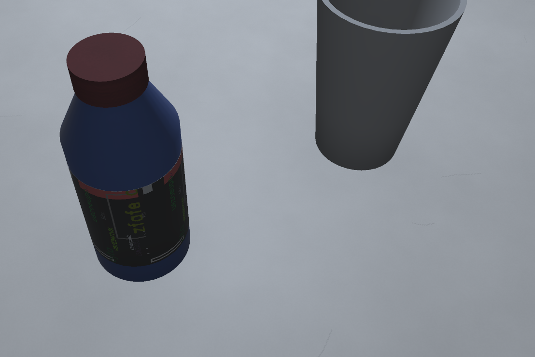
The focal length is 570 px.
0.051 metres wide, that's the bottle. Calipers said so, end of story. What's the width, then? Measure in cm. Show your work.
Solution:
True size = 5.1 cm (your figure)
Answer: 5.1 cm
